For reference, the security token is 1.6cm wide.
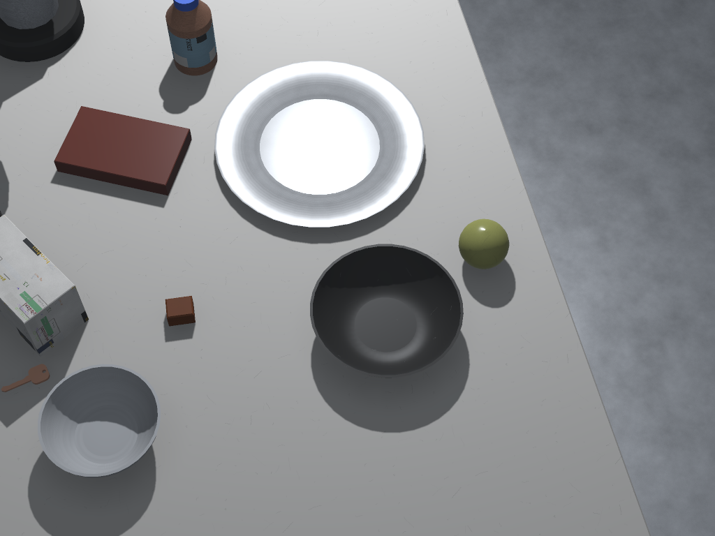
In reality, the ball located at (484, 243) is 5cm wide.
